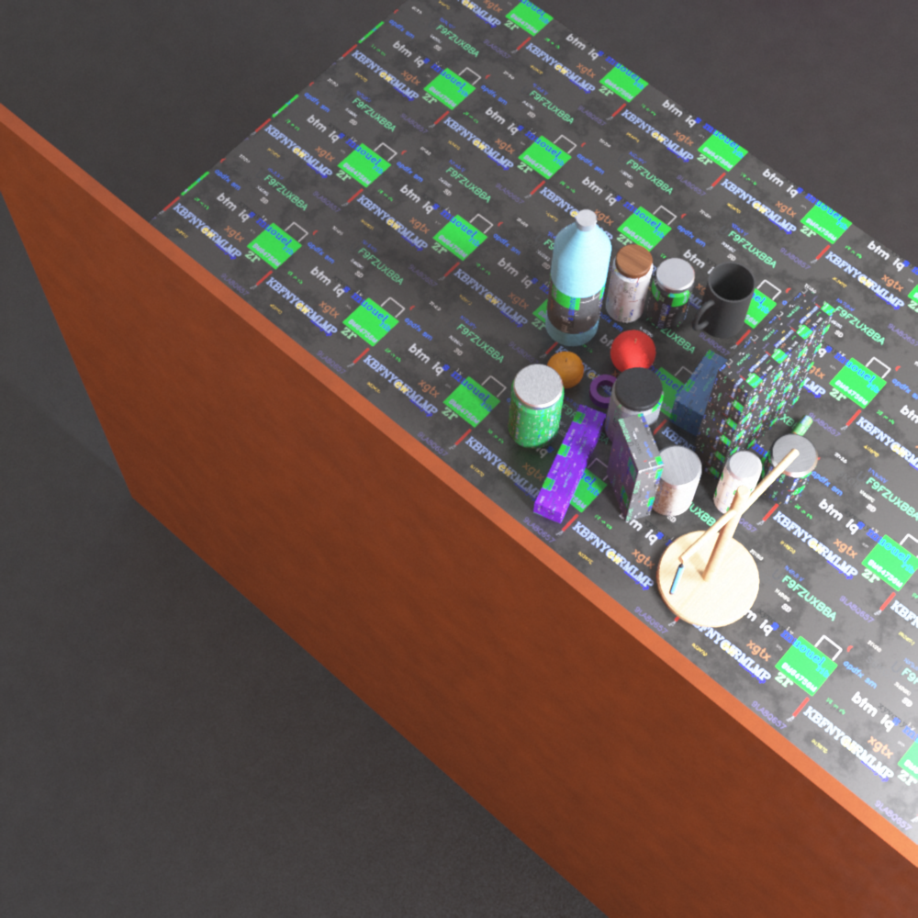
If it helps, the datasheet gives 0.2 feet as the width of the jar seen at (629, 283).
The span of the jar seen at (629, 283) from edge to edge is 0.2 feet.
